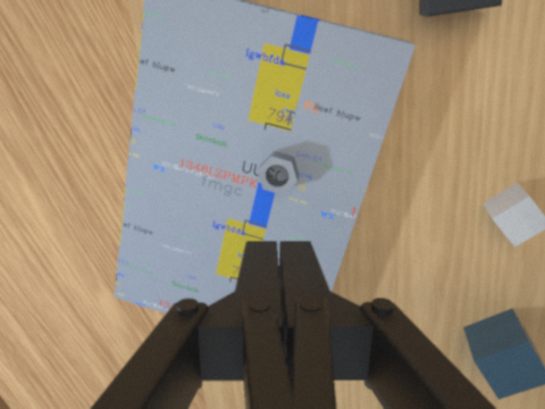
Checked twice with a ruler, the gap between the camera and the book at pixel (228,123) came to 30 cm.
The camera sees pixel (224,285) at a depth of 34.9 cm.
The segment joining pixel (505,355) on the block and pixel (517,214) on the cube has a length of 9.6 cm.
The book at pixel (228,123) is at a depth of 30 cm.
